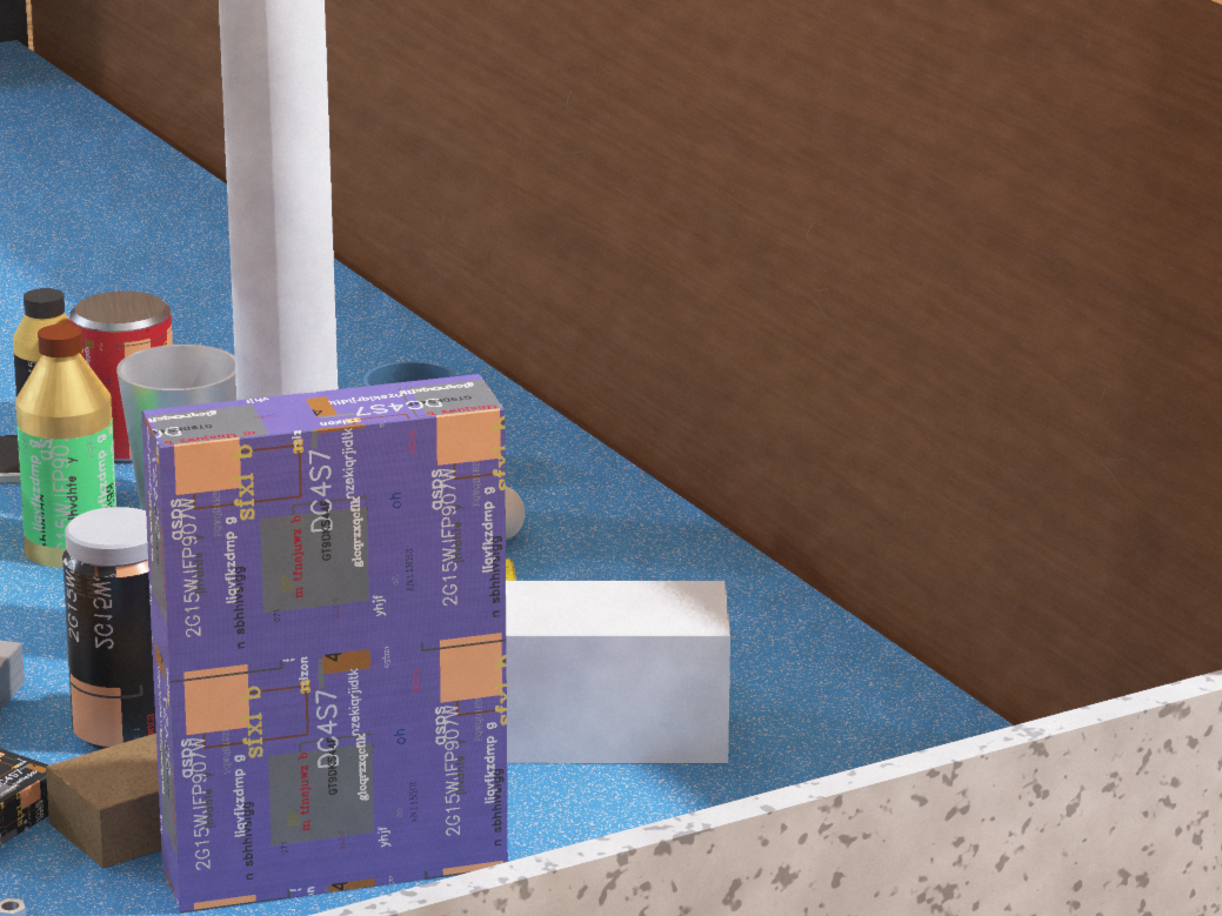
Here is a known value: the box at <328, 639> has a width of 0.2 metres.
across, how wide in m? 0.2 metres
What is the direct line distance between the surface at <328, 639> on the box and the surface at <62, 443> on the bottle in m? 0.5 metres
